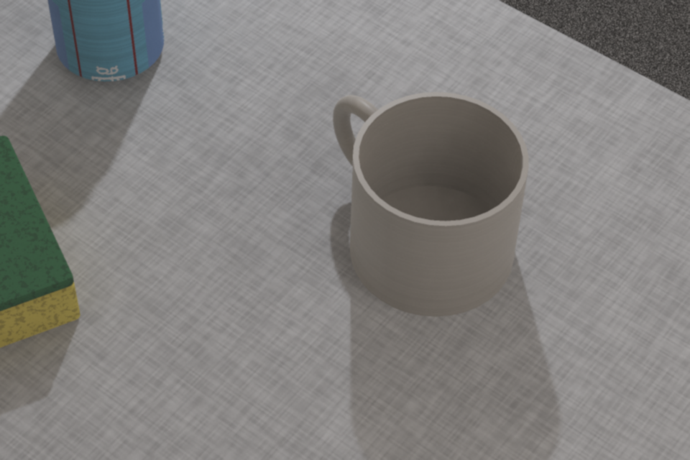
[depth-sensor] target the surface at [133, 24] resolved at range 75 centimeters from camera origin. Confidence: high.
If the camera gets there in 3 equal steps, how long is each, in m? 0.25 m
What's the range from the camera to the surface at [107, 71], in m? 0.767 m
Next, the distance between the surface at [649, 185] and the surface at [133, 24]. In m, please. 0.249 m
